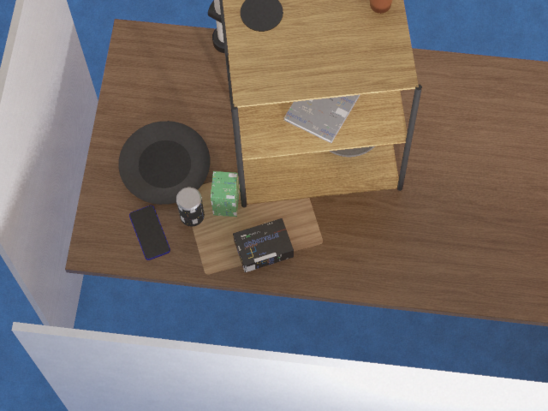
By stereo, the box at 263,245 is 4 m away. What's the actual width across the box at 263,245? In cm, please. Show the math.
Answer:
Distance from the camera: about 400.0 cm (given)
Edges: (238, 253), (288, 237)
Size in pixels = sqrt((288 - 238)^2 + (253 - 237)^2) = 52 px
Focal length: about 1270 px
Real size = distance from the camera * size in pixels / focal length = 400.0 * 52 / 1270 = 16.4 cm
